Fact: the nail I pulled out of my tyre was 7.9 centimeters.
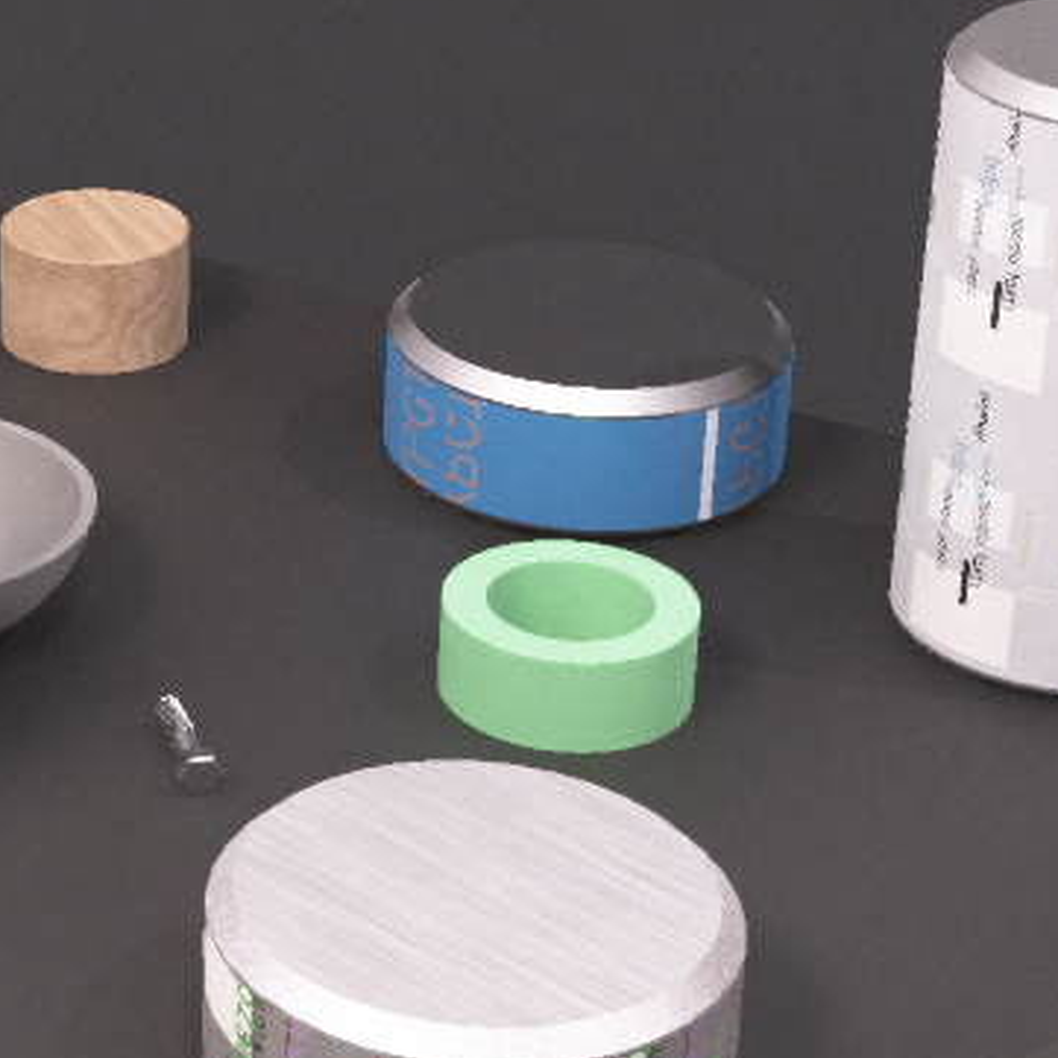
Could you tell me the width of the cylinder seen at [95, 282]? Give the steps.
Depth ≈ 85.0 cm
Edge pixels: (1, 282), (186, 282)
Span in pixels = 186 - 1 = 185 px
Focal length ≈ 3760 px
Actual span = depth * span in pixels / focal length = 85.0 * 185 / 3760 = 4.2 cm
